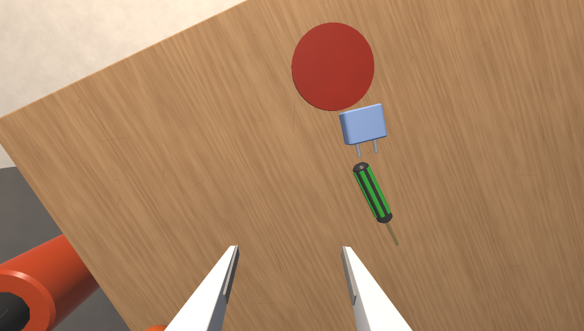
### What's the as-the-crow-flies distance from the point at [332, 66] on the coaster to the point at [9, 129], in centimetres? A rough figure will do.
33

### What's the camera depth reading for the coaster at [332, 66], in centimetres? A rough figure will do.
24

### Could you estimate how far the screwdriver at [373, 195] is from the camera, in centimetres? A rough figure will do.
25

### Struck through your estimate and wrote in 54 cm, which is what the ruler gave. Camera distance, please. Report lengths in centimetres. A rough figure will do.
54

